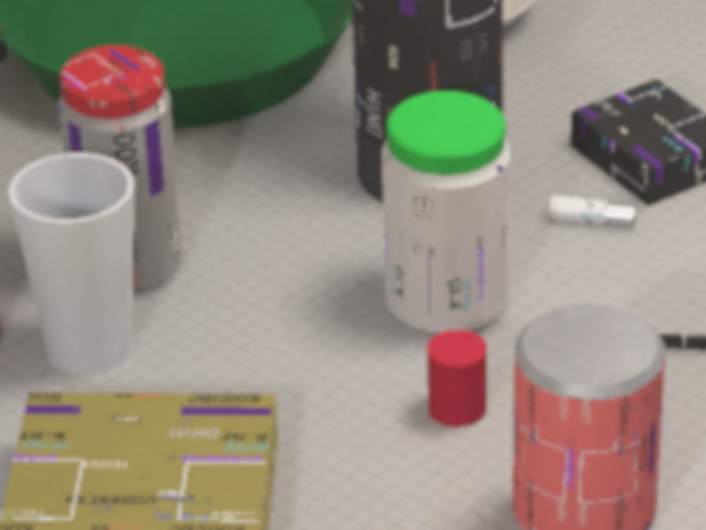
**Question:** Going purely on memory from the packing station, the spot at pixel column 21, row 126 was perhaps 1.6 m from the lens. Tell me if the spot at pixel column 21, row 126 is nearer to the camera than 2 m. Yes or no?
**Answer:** yes

